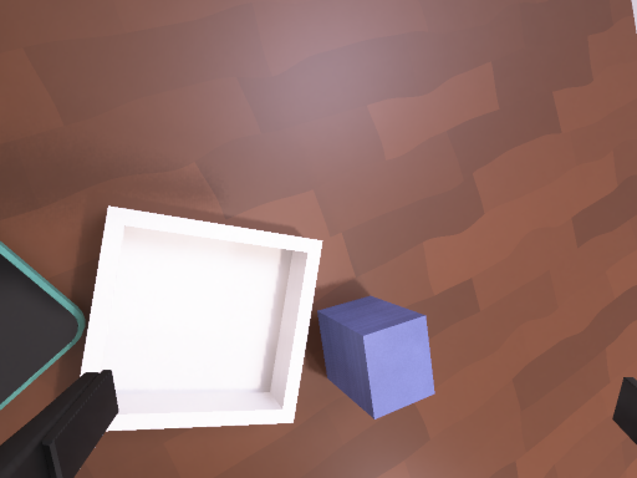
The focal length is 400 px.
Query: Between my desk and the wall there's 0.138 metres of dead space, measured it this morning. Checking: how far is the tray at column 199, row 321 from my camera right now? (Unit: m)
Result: 0.2
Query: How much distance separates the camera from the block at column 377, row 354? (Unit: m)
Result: 0.187
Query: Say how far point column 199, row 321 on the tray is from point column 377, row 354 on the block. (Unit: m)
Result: 0.088
